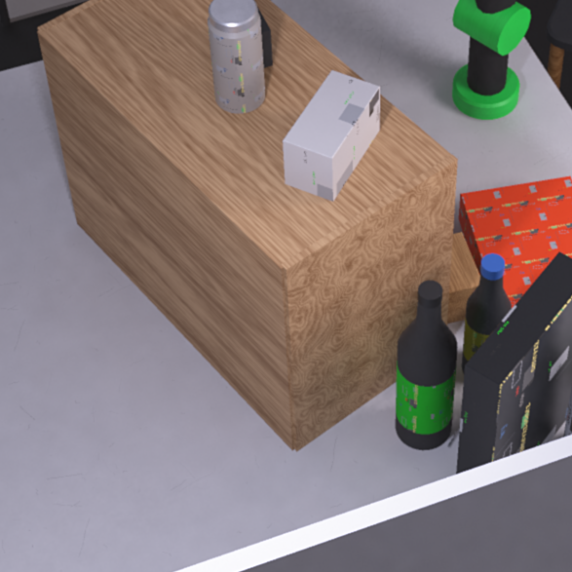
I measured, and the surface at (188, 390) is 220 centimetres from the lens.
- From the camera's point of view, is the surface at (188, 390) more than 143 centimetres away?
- Yes.
